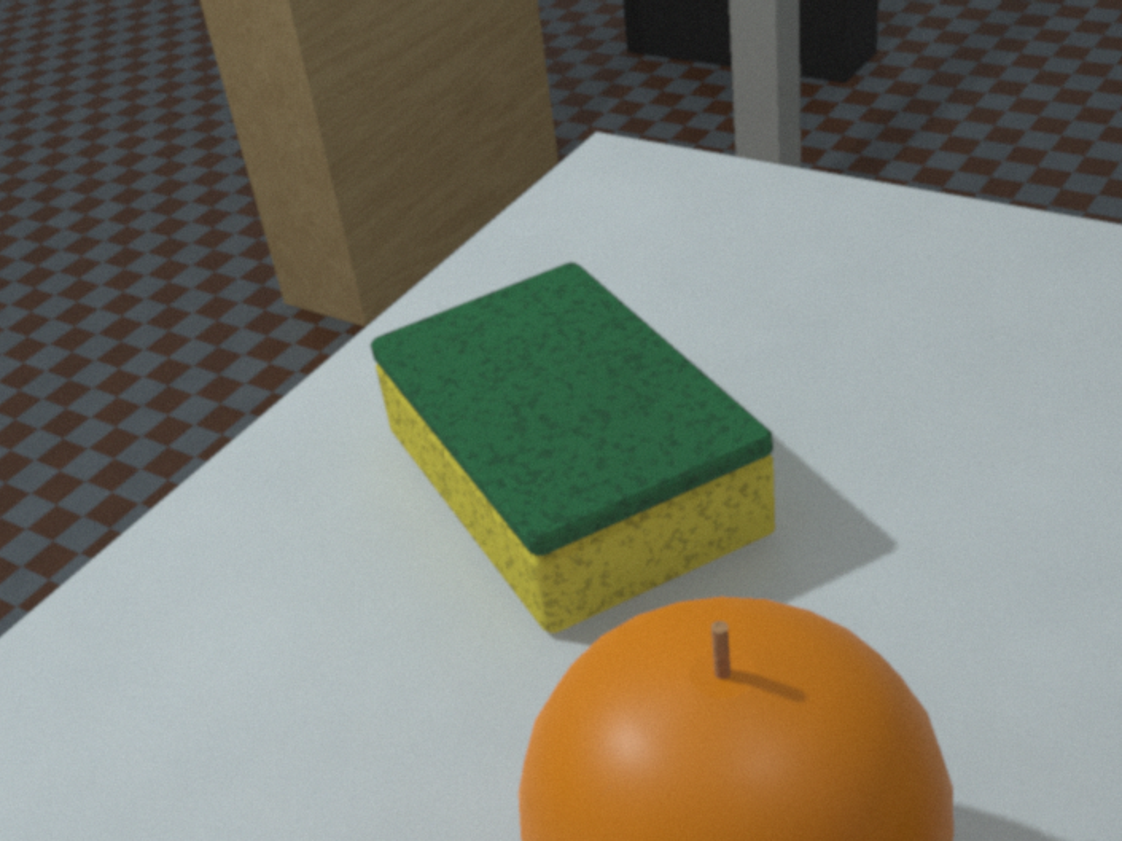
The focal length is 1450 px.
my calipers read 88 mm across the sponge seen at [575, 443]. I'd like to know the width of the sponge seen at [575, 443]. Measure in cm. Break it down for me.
True span ~ 8.8 cm (as stated)
There's nothing to calculate: the width is 8.8 cm.
